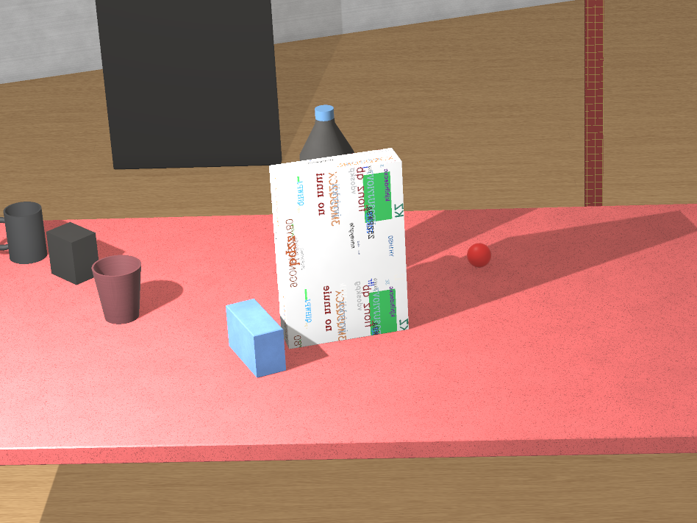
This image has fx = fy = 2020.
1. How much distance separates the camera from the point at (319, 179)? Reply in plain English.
It's roughly 3.03 metres from the lens.
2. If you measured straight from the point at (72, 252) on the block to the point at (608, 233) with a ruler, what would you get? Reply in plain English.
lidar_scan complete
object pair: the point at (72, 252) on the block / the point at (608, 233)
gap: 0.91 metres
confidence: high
0.91 metres
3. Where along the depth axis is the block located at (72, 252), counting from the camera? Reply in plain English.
The depth is 3.35 metres.
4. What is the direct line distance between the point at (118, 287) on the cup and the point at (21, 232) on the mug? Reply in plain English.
Straight line: 0.32 metres.
